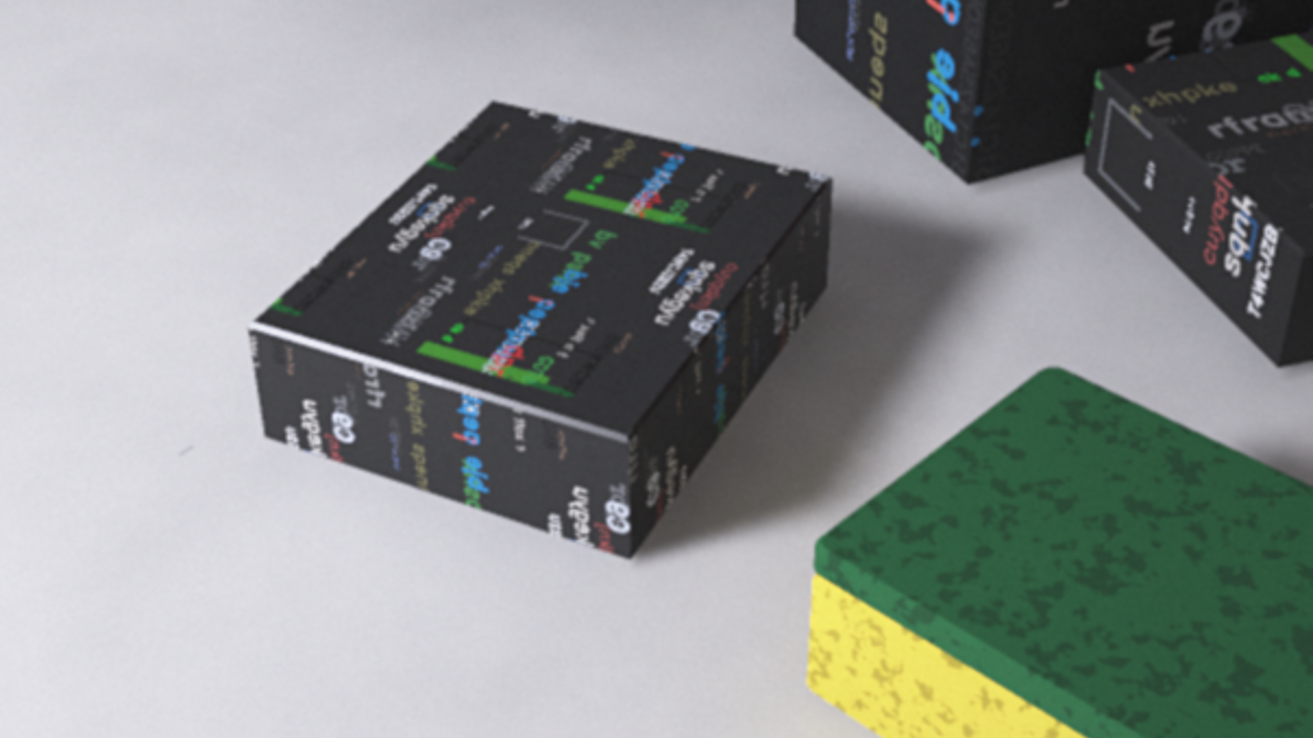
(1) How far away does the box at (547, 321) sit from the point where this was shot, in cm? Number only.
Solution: 34.3
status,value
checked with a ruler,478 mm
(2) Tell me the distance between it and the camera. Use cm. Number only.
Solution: 47.8
